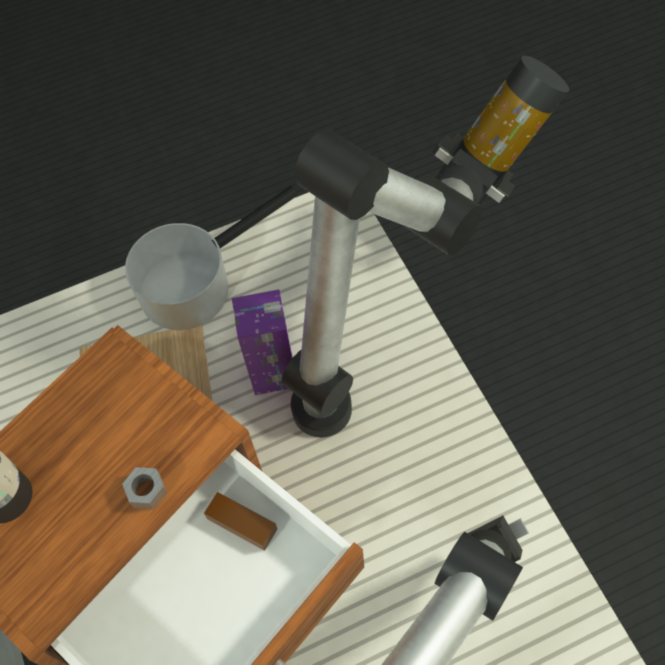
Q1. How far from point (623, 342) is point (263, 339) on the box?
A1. about 145.4 cm

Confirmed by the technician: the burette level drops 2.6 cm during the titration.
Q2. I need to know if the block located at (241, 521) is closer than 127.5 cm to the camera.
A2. yes

